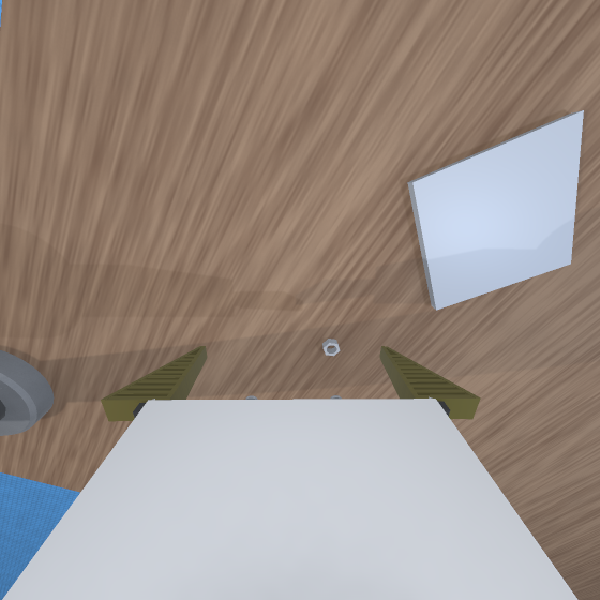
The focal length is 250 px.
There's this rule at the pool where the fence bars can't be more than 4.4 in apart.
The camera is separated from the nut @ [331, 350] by 8 in.
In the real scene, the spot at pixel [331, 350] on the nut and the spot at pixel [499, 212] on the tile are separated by 6 in, point to point.
